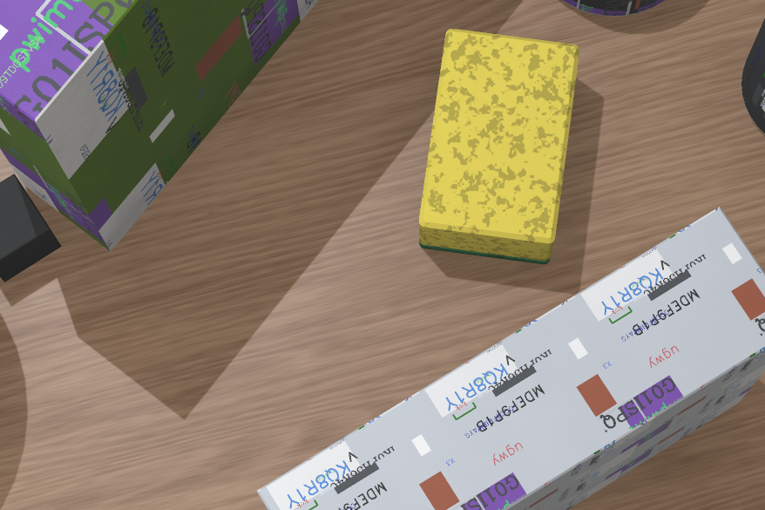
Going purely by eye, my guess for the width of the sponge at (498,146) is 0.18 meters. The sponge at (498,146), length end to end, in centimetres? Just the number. 10.2
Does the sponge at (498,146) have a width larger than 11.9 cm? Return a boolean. false
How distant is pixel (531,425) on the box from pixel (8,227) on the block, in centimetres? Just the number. 29.1
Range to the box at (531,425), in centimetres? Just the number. 78.7
